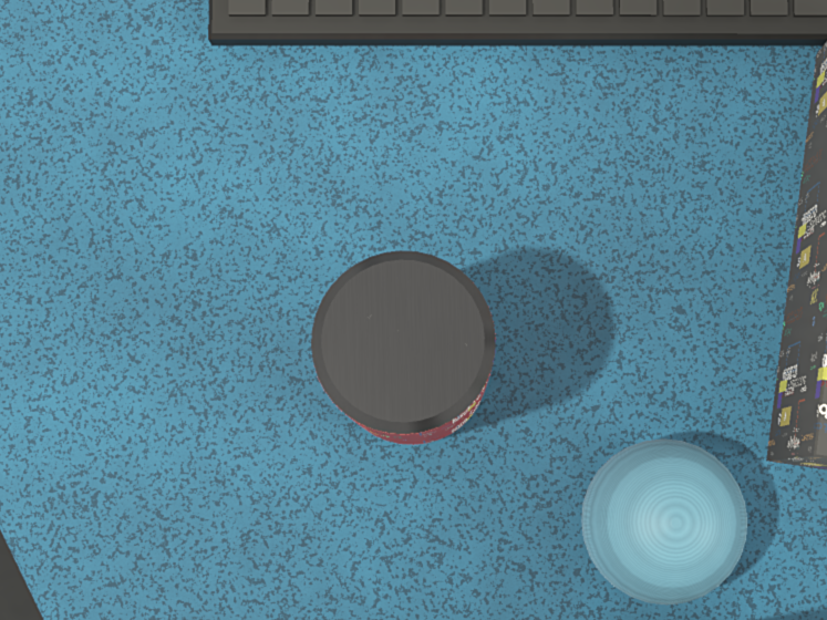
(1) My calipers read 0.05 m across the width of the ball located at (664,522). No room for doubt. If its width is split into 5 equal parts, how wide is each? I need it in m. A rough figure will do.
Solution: 0.01
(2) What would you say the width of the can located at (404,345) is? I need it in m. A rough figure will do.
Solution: 0.05
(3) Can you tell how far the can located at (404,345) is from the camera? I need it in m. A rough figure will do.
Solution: 0.41
